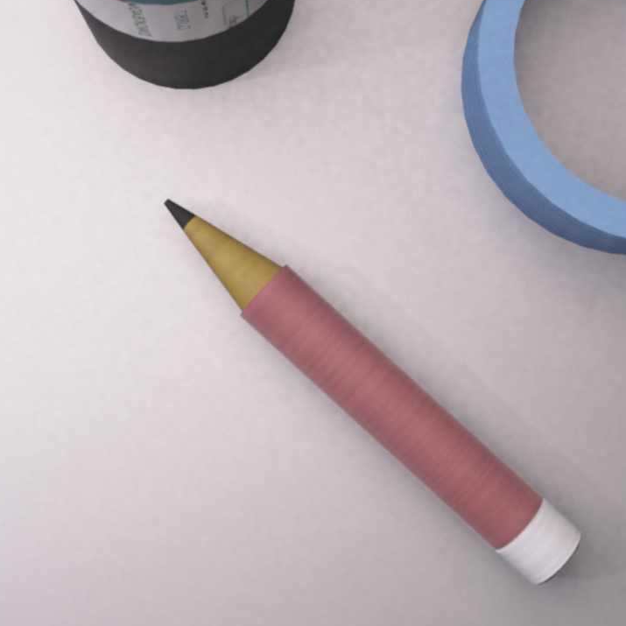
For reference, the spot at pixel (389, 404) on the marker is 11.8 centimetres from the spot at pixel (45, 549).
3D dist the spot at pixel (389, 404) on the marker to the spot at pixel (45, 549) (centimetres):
11.8
